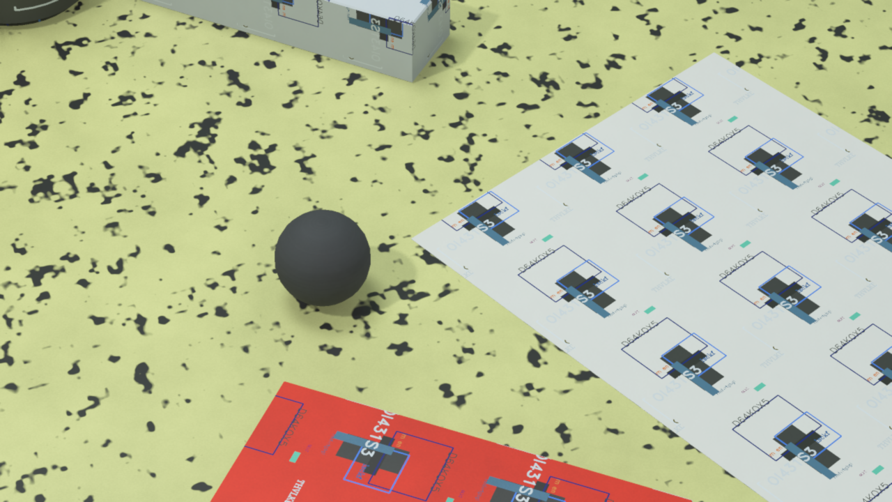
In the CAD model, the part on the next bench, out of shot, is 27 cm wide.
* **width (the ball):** 4 cm
